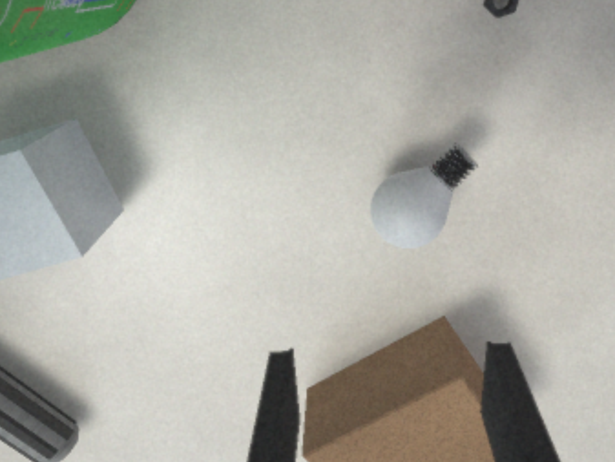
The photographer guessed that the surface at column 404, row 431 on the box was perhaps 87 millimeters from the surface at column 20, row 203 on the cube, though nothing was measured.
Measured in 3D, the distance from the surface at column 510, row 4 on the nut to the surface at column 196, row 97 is 107 millimeters.
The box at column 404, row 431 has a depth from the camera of 198 millimeters.
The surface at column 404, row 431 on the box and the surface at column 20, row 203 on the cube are 147 millimeters apart.
